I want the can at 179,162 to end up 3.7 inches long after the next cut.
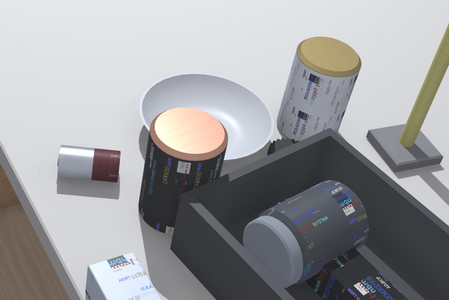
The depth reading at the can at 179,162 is 28.1 inches.
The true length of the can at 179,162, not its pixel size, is 5 inches.
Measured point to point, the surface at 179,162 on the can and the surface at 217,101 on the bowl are 9.3 inches apart.
